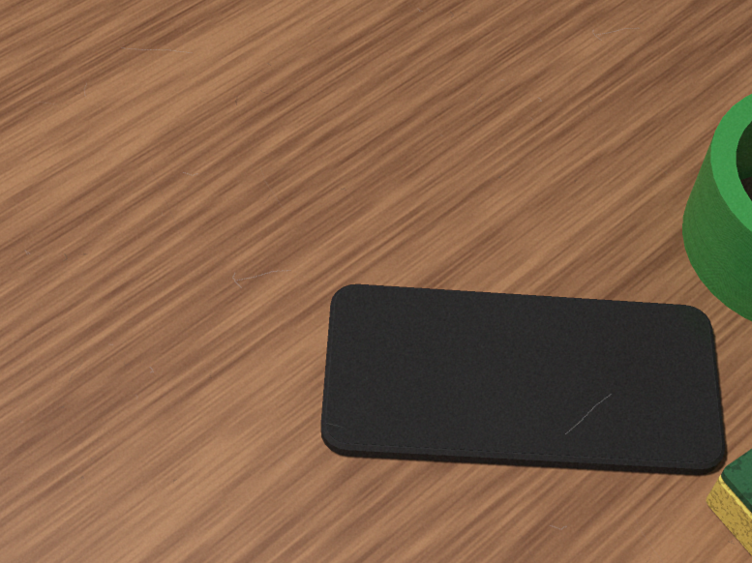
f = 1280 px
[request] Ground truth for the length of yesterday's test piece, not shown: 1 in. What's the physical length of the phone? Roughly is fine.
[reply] 6 in
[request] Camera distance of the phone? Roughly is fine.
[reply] 20 in
